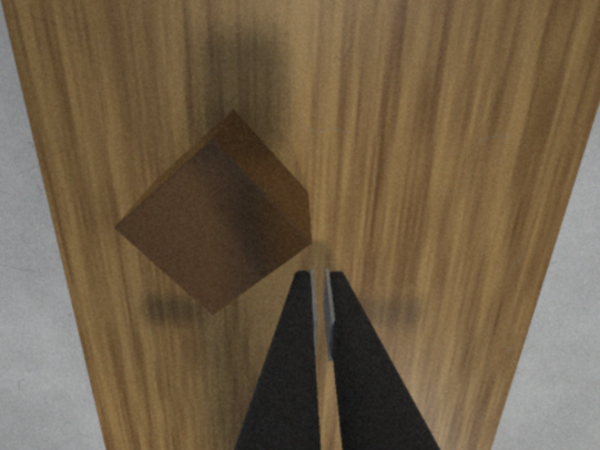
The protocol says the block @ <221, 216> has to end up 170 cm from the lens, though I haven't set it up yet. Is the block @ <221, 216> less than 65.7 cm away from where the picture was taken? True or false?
true
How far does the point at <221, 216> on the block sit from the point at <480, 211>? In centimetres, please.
11.3 cm
